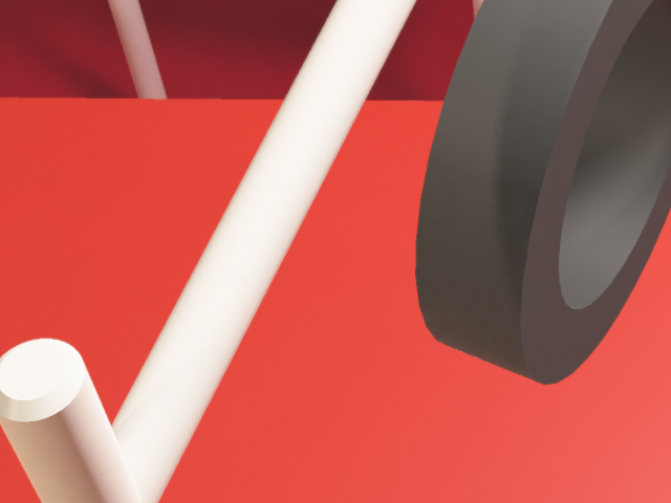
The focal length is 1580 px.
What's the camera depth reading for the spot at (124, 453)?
around 24 centimetres
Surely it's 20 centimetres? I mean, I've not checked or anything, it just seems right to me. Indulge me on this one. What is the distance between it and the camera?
around 24 centimetres
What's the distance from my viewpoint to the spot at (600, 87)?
around 31 centimetres
